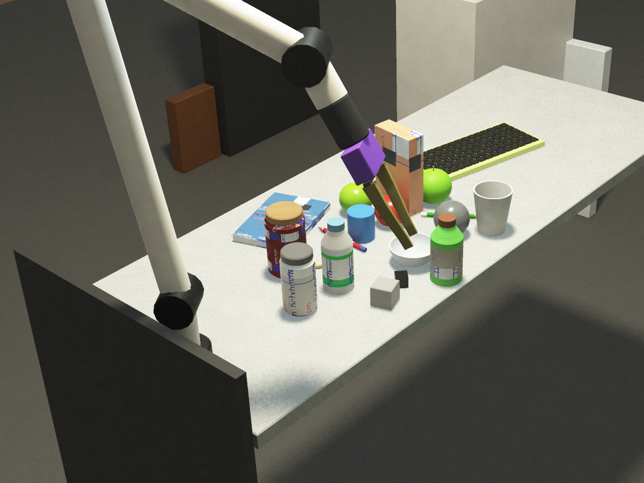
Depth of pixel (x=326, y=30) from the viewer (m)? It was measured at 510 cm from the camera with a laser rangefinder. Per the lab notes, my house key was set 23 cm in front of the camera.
5.1 m.
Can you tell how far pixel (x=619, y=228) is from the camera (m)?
3.4 m.
